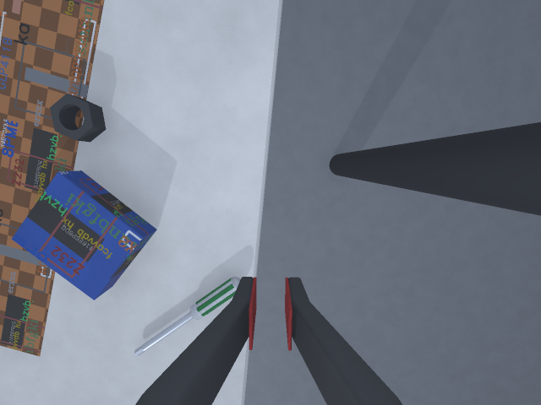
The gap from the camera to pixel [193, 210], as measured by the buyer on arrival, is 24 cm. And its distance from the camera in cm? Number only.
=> 24
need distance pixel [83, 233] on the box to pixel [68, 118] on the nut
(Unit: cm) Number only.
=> 9.7
